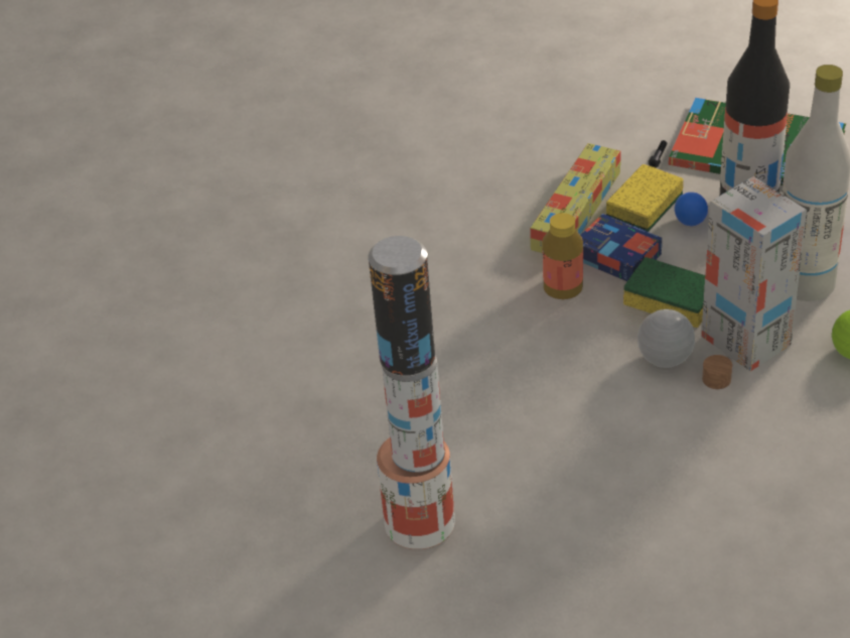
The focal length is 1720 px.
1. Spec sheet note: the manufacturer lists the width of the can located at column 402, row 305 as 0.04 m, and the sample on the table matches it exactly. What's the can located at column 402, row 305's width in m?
0.04 m.
